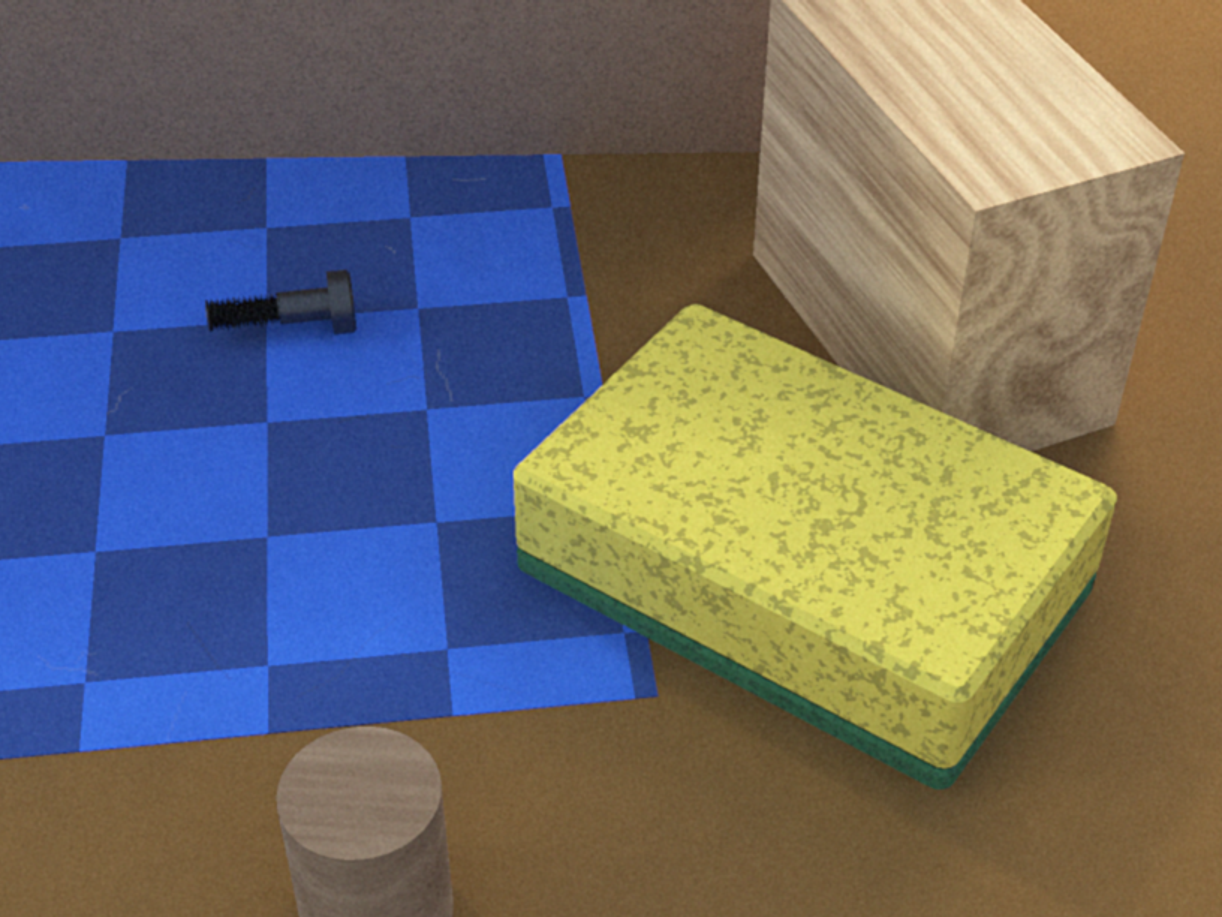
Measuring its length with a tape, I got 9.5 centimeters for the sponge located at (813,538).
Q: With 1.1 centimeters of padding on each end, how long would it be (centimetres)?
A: 11.7 centimeters
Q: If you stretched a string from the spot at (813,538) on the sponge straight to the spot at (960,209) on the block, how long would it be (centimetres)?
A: Roughly 6.3 centimeters
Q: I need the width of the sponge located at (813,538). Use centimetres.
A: Roughly 6.3 centimeters
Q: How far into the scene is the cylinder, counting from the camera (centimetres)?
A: Roughly 28.7 centimeters
